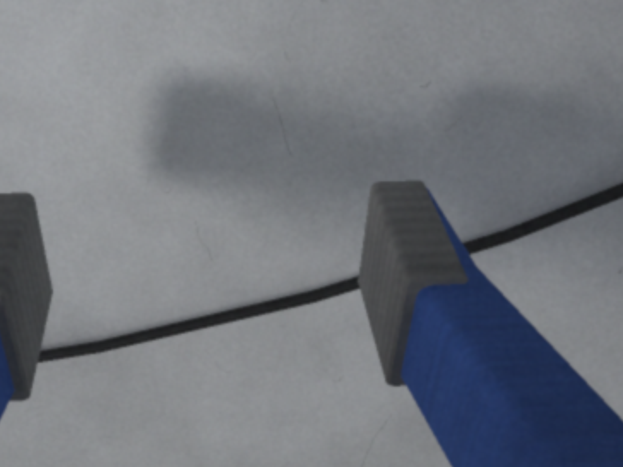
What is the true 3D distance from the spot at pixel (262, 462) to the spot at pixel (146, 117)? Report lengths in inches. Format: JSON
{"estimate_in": 3.9}

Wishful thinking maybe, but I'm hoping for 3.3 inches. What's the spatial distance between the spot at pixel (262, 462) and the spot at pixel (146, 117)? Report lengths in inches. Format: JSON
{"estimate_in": 3.9}

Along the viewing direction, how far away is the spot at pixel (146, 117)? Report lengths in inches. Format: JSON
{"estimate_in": 6}

